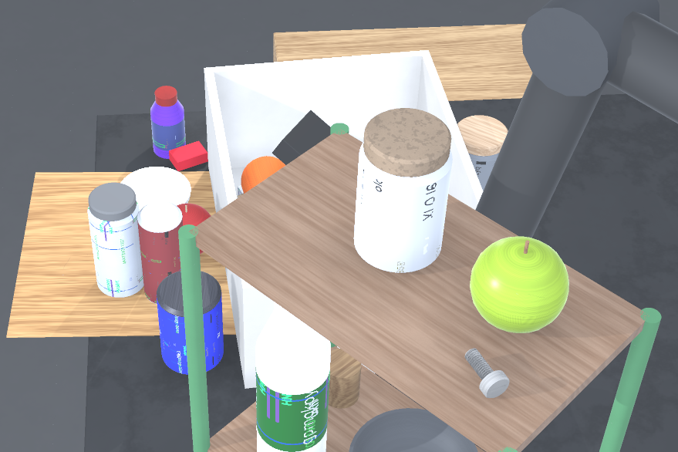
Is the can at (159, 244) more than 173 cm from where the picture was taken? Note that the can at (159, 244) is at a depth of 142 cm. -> no
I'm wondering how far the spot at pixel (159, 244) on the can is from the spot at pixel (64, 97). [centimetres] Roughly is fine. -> 184
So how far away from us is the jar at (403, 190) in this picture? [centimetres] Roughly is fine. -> 80
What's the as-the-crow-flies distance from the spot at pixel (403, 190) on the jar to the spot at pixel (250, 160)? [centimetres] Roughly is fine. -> 88
